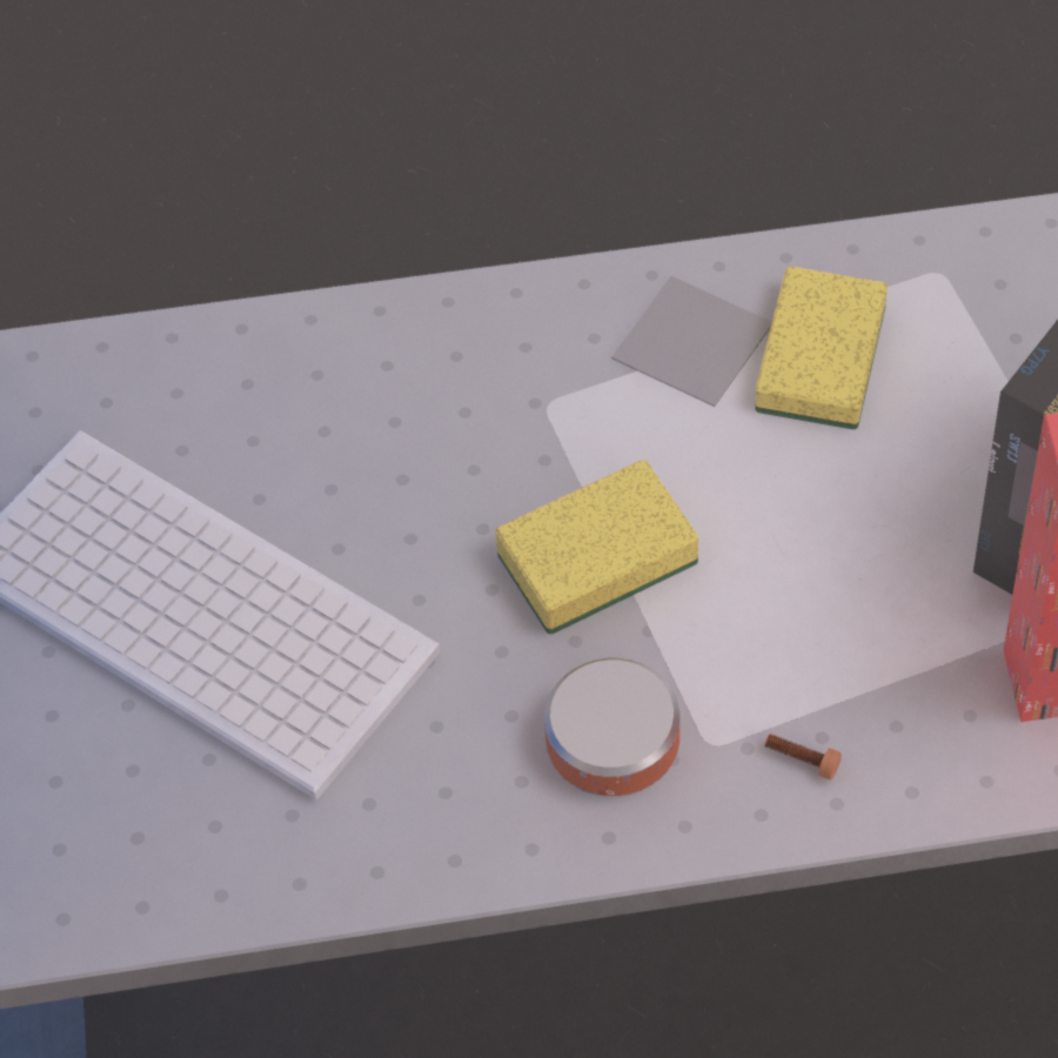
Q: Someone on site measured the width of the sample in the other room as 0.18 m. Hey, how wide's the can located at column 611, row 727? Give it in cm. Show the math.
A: Depth ≈ 182.6 cm
Opposite edges: (544, 727), (678, 727)
Span in the image = 678 − 544 = 134 px
Focal length ≈ 2930 px
Physical span = depth × span in the image ÷ focal length = 182.6 × 134 ÷ 2930 = 8.4 cm
